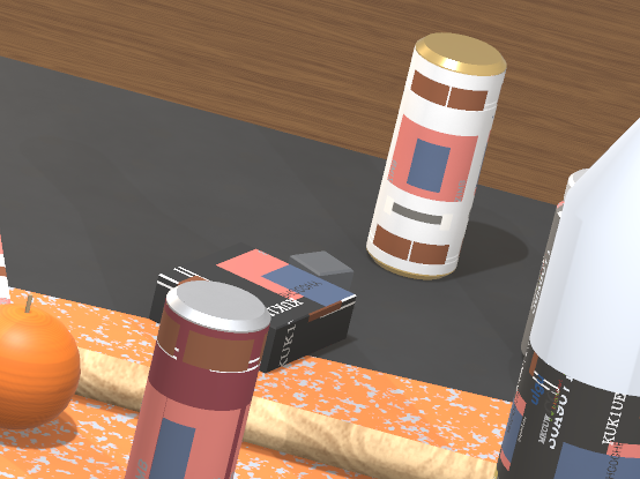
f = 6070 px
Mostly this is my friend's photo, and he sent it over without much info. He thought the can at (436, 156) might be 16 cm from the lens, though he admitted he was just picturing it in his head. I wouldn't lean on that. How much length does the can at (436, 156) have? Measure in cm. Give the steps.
Distance ≈ 344.1 cm
Opposite edges: (405, 276), (465, 35)
Size in the image = √((465 - 405)² + (276 - 35)²) = 248 px
Real size = distance · size in the image / focal length = 344.1 · 248 / 6070 = 14.1 cm
